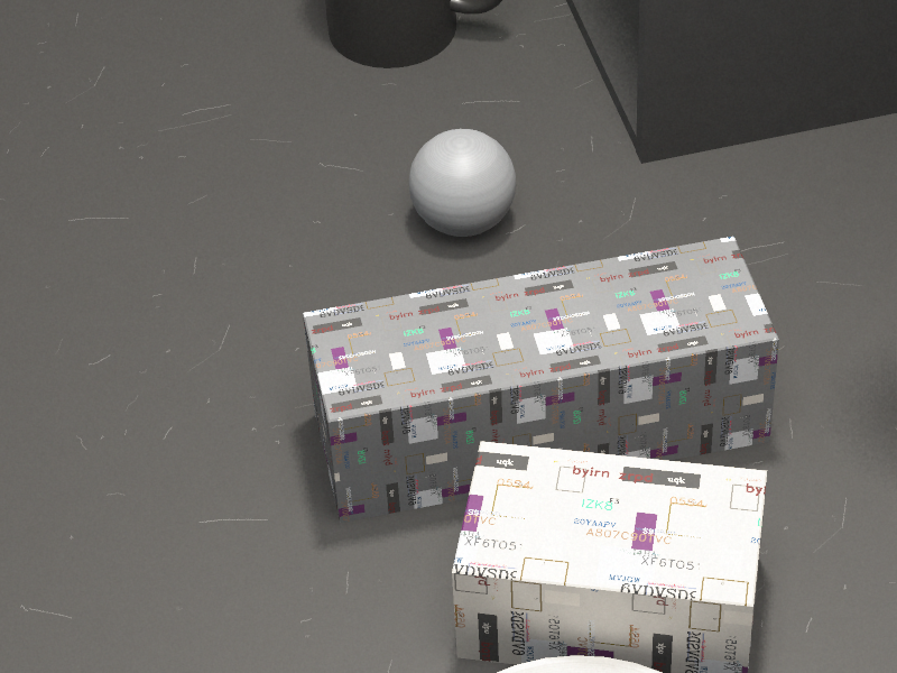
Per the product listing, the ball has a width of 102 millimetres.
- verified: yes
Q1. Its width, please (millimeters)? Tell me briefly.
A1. 102 millimetres wide.

